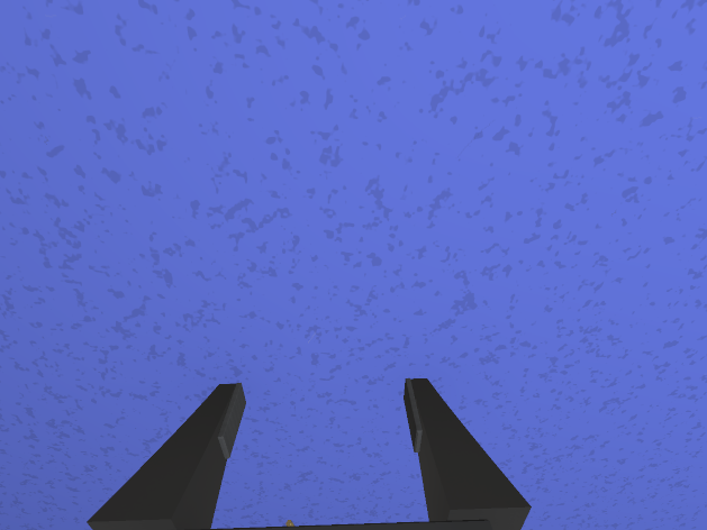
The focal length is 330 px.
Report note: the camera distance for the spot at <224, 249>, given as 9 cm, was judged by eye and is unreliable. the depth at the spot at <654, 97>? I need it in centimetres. 8.7
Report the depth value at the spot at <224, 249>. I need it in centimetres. 10.3
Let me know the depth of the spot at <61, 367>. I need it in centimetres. 12.4
